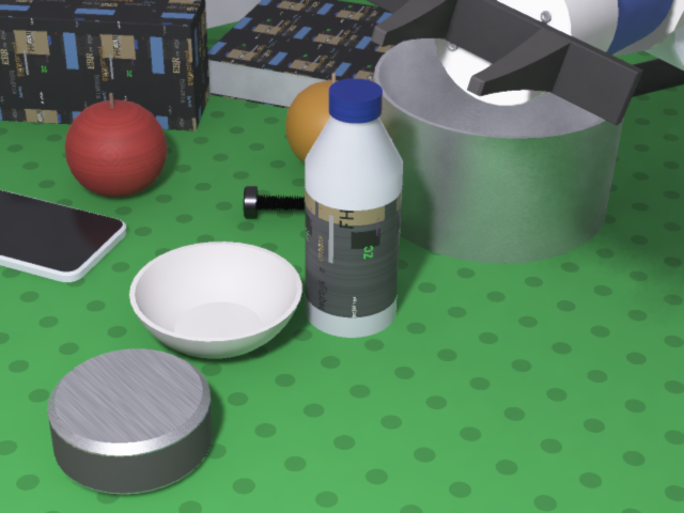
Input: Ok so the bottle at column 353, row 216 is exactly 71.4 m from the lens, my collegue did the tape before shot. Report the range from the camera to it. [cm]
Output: That 71.4 m doesn't fit this picture. I'd estimate 71.4 centimetres.
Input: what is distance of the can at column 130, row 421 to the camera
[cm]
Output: 64.4 centimetres.
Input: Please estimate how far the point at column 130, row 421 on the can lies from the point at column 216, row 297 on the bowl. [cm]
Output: 15.6 centimetres.
